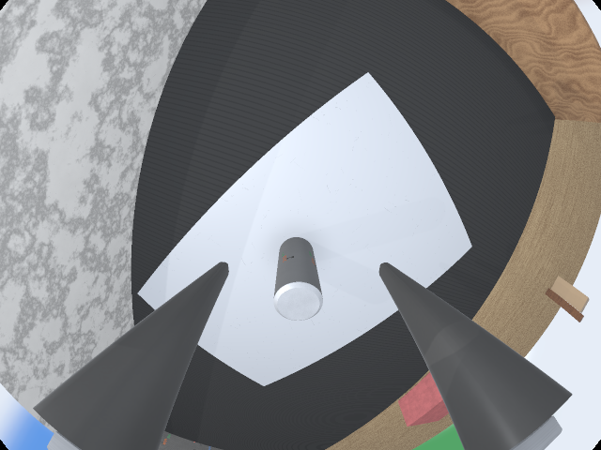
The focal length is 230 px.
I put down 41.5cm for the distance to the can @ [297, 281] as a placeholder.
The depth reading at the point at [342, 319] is 40.8cm.
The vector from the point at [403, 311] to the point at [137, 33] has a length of 66.1cm.
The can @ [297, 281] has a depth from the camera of 22.9cm.
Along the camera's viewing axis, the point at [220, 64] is 26.5cm out.
